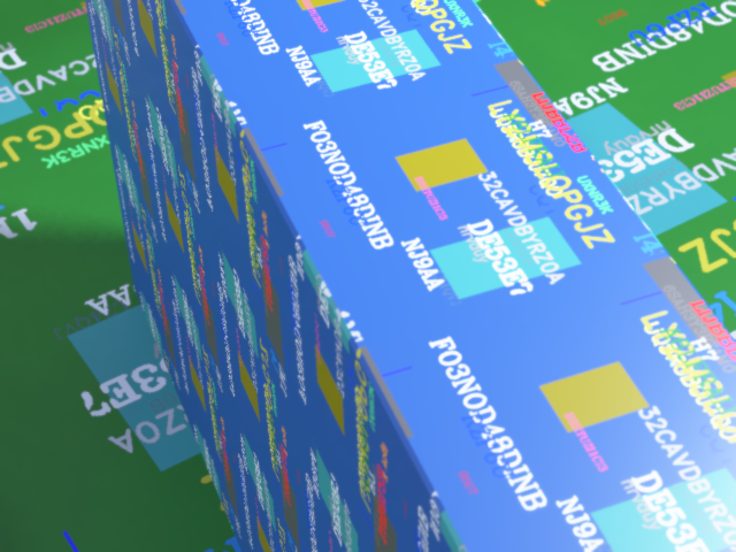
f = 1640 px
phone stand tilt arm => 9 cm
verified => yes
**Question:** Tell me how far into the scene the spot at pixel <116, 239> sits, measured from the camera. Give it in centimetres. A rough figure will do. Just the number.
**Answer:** 60

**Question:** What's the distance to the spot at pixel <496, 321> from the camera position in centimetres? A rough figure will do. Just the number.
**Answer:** 28

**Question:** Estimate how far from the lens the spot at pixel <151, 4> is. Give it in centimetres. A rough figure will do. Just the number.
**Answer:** 38

